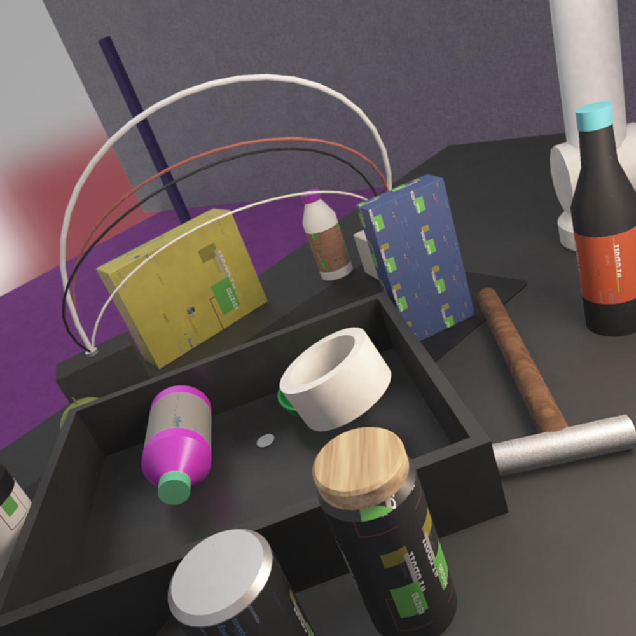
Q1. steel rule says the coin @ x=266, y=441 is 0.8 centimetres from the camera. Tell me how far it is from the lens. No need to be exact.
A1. It looks closer to 64 centimetres, so I'd double-check that 0.8 centimetres.

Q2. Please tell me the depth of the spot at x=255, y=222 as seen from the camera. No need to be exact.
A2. 406 centimetres

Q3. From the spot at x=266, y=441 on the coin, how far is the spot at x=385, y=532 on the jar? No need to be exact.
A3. 31 centimetres

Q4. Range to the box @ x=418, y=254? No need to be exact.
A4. 68 centimetres

